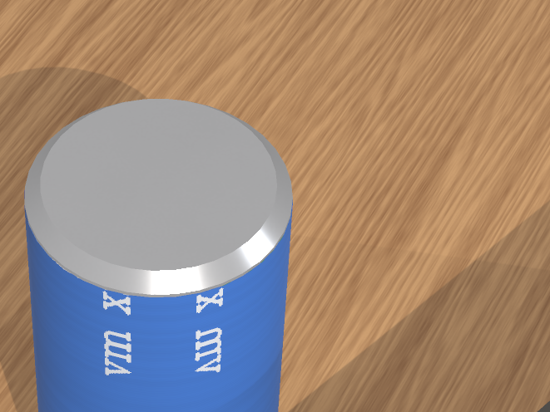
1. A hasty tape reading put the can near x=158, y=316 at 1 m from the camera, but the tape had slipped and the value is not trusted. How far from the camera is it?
The camera is separated from the can near x=158, y=316 by 0.503 m.
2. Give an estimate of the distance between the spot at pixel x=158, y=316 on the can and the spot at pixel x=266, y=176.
The distance from the spot at pixel x=158, y=316 on the can to the spot at pixel x=266, y=176 is 0.045 m.
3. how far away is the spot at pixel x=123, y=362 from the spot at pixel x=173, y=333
The vector from the spot at pixel x=173, y=333 to the spot at pixel x=123, y=362 has a length of 0.017 m.
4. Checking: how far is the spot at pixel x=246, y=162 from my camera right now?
Relative to the camera, the spot at pixel x=246, y=162 sits at a depth of 0.522 m.
